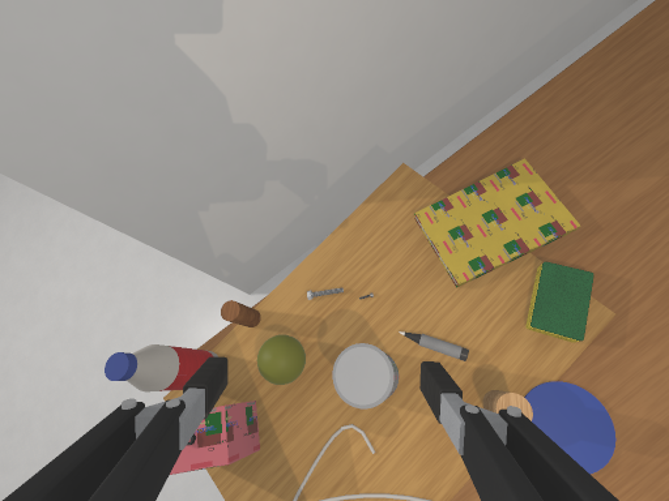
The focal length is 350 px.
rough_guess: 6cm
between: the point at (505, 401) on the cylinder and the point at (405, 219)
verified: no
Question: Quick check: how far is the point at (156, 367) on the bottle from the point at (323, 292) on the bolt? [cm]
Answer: about 23.7cm

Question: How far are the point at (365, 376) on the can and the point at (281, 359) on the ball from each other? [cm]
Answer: about 13.1cm

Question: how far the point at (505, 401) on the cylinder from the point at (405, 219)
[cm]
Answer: about 28.2cm

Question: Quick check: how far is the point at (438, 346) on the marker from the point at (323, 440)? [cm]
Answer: about 19.9cm

